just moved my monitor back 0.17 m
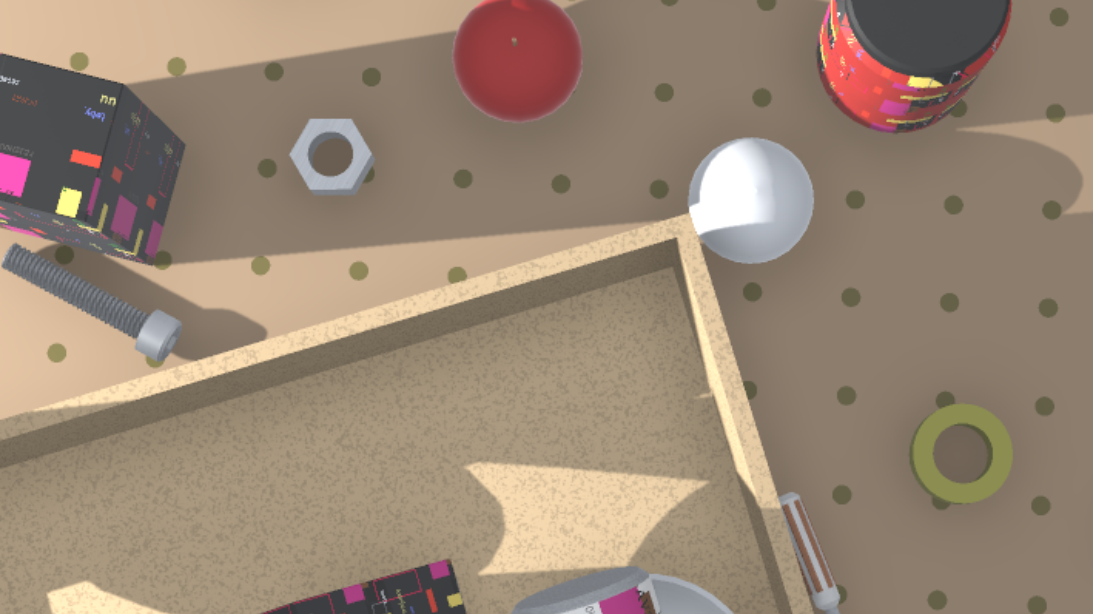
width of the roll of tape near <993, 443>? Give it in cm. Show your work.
Depth ≈ 131.9 cm
Opposite edges: (910, 454), (1012, 454)
Apparent size = 1012 − 910 = 102 px
Focal length ≈ 2480 px
Real size = depth × apparent size ÷ focal length = 131.9 × 102 ÷ 2480 = 5.4 cm
